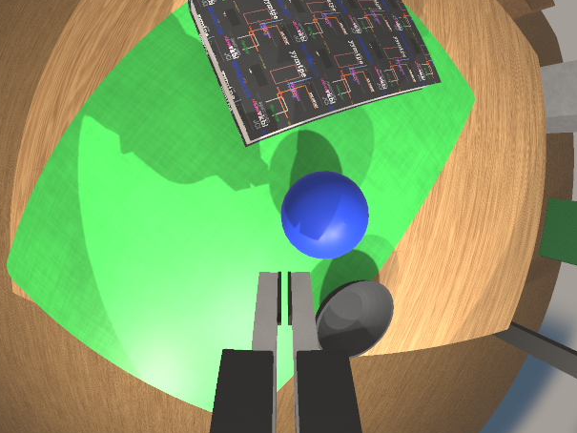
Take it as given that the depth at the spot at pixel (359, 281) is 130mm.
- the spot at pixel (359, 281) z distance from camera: 130mm
